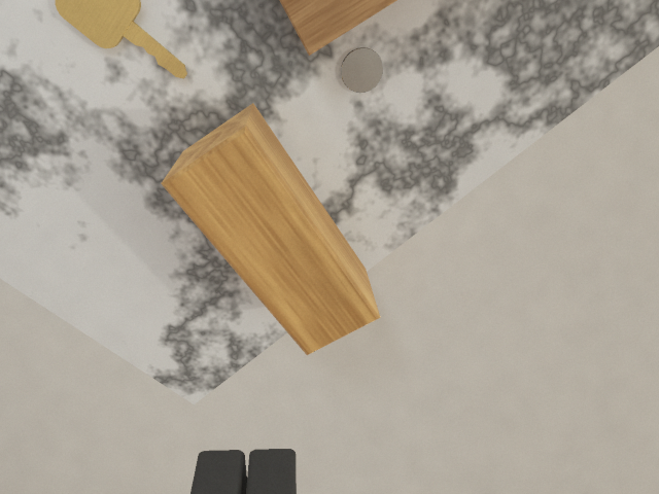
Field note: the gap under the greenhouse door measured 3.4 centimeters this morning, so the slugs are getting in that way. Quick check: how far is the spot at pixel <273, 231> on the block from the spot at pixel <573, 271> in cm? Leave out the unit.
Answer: 18
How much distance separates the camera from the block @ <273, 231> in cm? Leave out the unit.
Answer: 18.4
